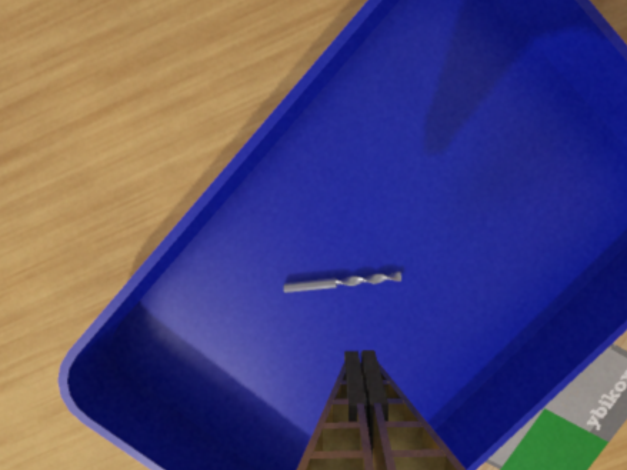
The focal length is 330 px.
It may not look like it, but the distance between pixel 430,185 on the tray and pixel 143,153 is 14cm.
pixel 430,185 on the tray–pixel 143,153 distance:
14cm
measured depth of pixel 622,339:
17cm
